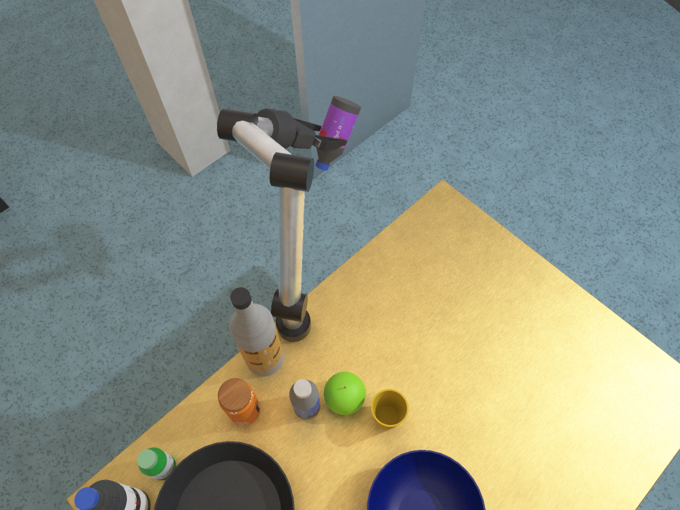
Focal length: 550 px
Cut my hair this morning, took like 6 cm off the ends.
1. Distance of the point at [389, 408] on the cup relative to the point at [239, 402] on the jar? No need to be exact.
~29 cm
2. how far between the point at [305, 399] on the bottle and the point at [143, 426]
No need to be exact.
~89 cm
